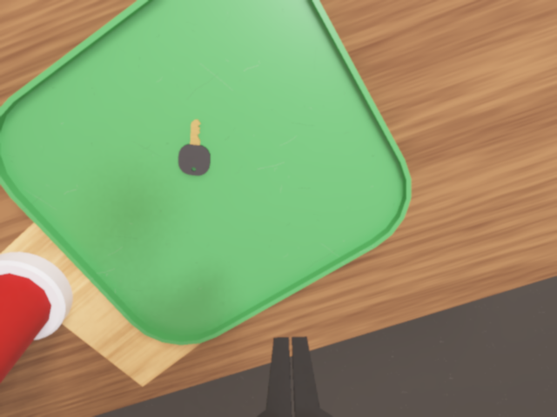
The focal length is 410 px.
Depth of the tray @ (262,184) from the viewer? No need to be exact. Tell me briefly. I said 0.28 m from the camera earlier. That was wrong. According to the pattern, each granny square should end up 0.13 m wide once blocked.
Maybe 0.38 m.
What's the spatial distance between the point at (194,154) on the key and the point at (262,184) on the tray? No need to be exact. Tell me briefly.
About 0.07 m, straight-line.
